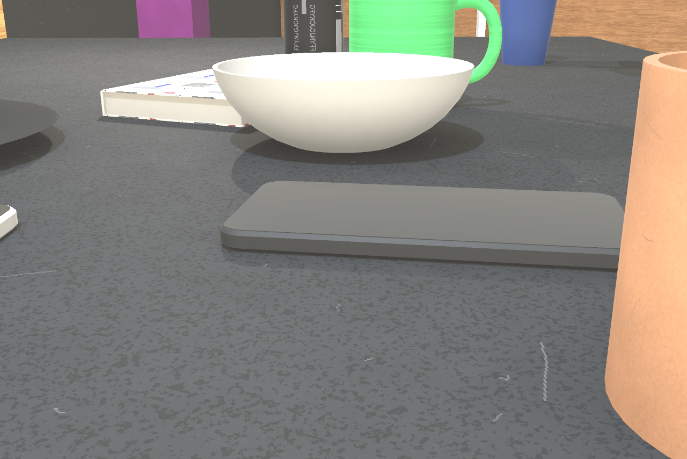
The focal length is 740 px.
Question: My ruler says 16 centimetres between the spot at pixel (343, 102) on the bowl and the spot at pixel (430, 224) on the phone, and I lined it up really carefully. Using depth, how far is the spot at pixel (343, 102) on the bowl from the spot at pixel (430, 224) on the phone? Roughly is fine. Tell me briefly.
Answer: 16 centimetres

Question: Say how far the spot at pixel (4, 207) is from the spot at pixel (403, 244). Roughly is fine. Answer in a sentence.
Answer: I get 21 centimetres.

